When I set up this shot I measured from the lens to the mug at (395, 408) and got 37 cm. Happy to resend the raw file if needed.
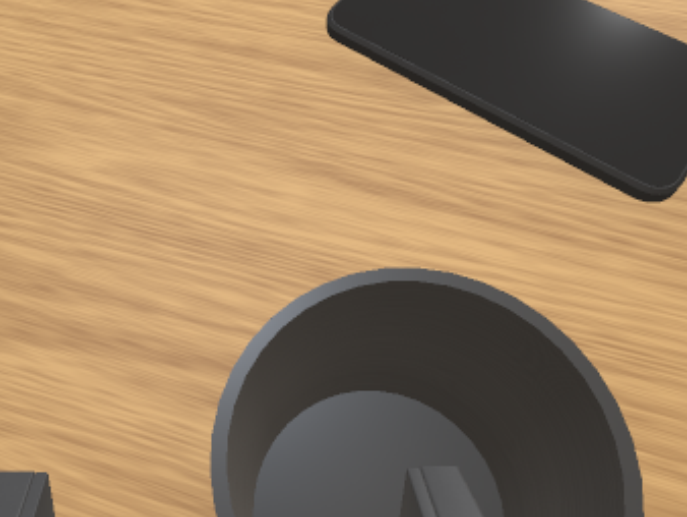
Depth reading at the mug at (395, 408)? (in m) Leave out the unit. 0.37
